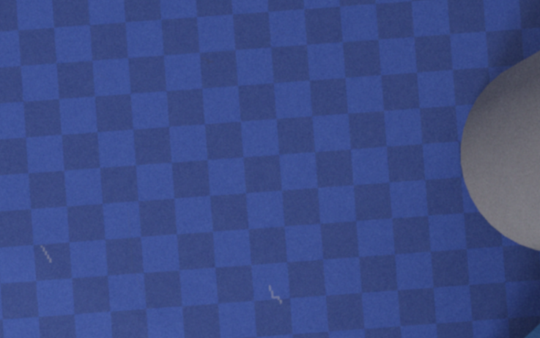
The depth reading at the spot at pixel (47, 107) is 272mm.
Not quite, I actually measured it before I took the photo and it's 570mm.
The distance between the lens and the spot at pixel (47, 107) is 570mm.
